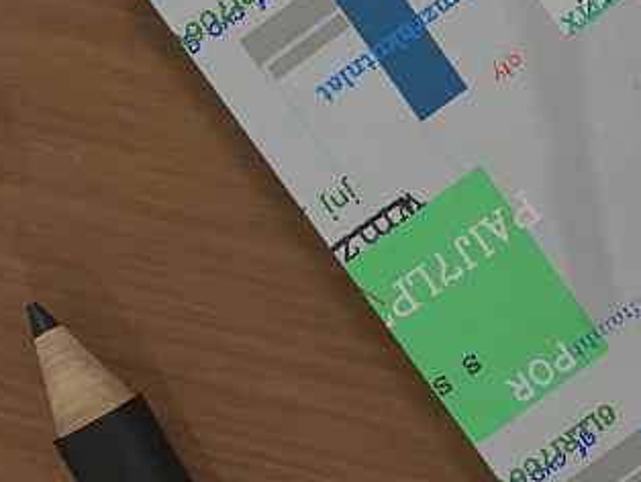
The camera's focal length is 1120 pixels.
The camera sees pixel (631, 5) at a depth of 193 millimetres.
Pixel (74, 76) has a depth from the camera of 216 millimetres.
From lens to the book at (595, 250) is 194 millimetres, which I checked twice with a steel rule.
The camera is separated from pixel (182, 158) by 215 millimetres.
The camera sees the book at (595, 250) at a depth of 194 millimetres.
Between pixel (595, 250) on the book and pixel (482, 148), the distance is 27 millimetres.
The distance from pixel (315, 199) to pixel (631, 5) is 64 millimetres.
